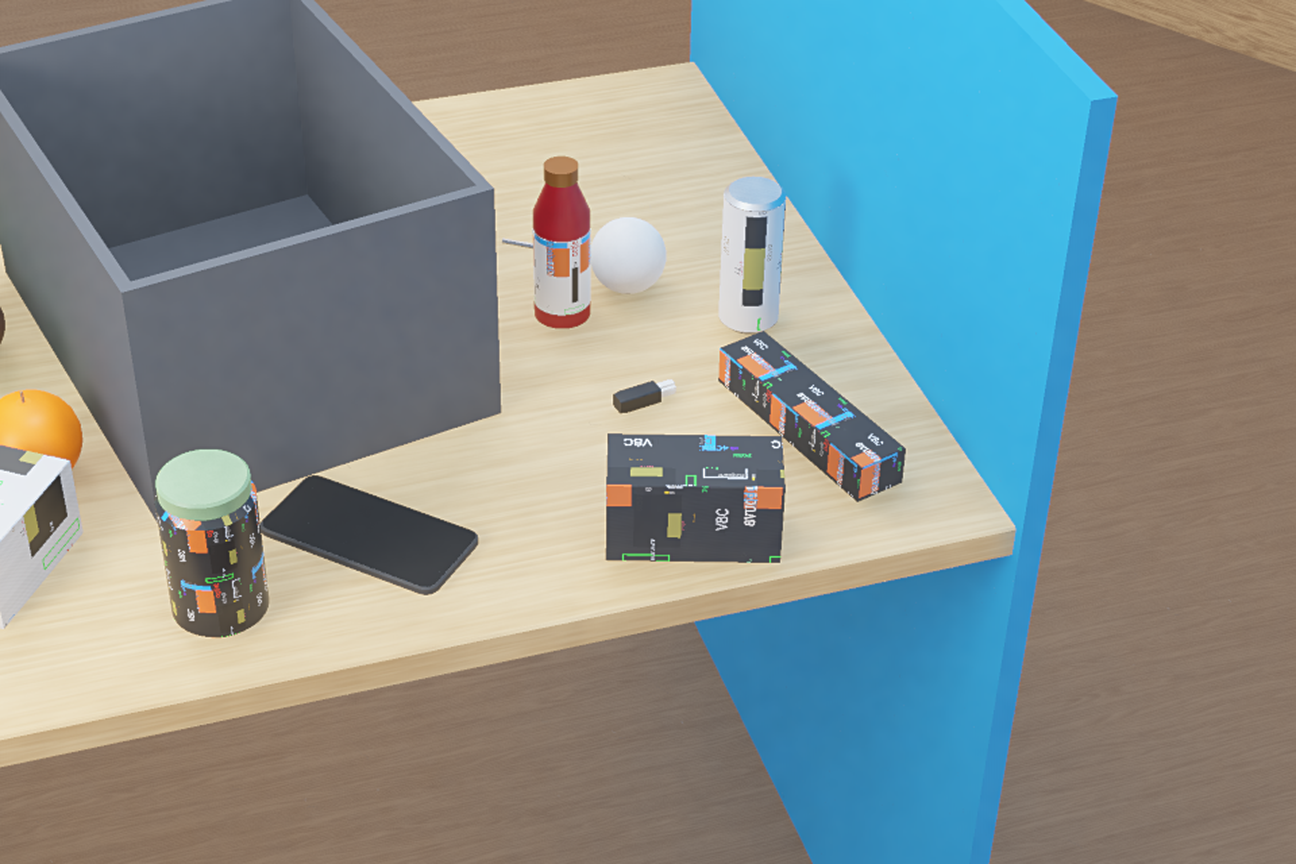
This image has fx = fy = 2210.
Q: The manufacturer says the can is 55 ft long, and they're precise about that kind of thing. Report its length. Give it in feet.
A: That 55 ft doesn't fit this picture. I'd estimate 0.5 ft.
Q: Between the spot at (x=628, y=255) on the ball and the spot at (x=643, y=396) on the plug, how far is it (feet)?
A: 0.5 ft
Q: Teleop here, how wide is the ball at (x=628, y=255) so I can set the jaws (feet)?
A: 0.2 ft
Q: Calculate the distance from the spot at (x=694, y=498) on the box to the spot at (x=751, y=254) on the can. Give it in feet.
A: 1 ft
